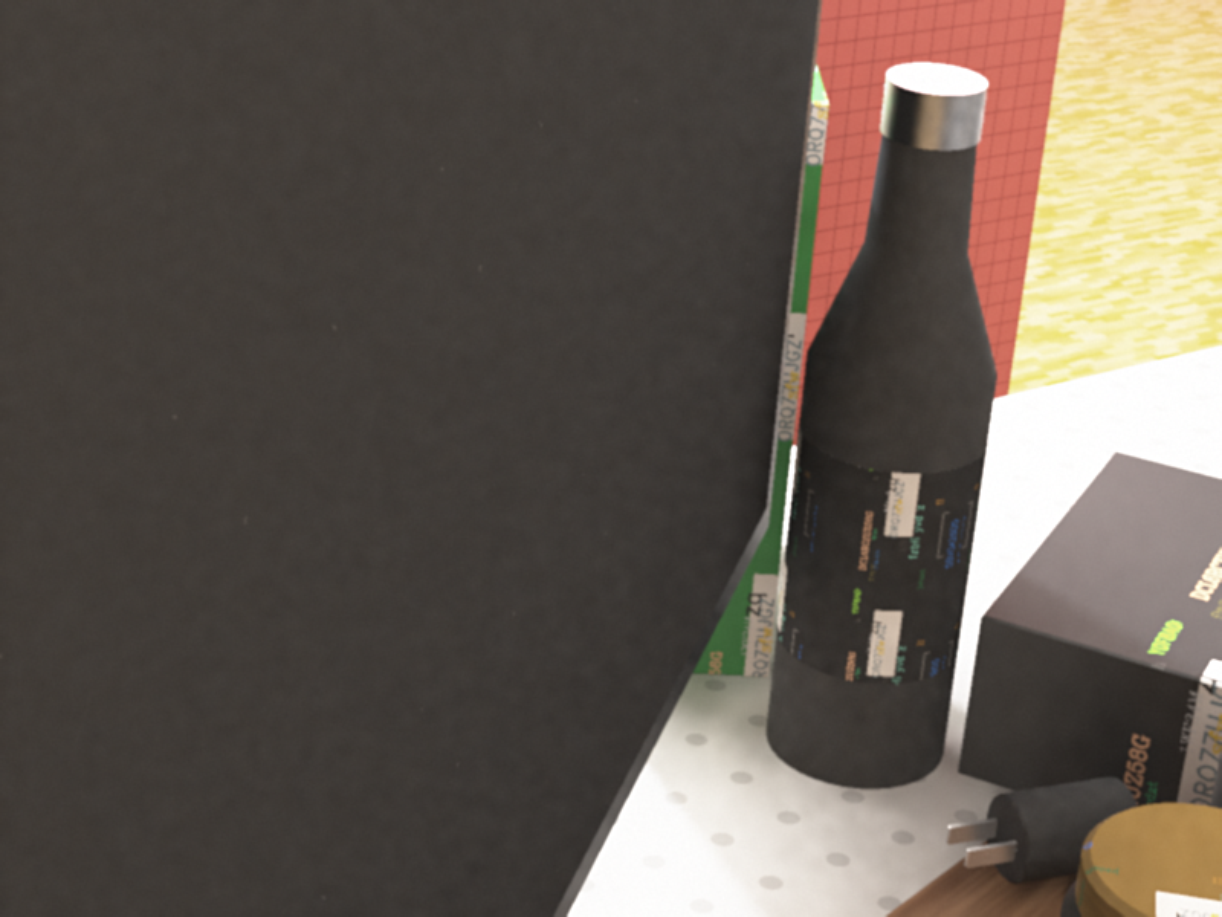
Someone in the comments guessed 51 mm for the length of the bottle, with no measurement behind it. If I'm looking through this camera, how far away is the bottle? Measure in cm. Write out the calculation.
Actual size ~ 23.5 cm
Endpoints: (854, 788), (935, 65)
Size in pixels = sqrt((935 - 854)**2 + (788 - 65)**2) = 728 px
Focal length ~ 2570 px
Depth = focal length * actual size / size in pixels = 2570 * 23.5 / 728 = 83.0 cm
